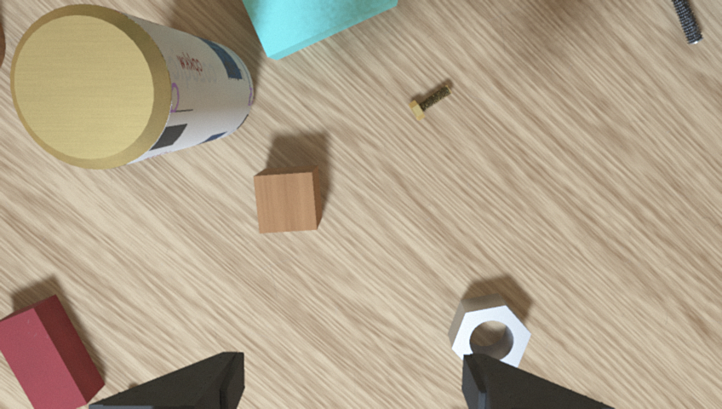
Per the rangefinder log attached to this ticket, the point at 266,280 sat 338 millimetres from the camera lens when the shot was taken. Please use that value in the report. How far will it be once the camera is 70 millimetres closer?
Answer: 268 millimetres
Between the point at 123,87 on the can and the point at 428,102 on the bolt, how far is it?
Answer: around 172 millimetres
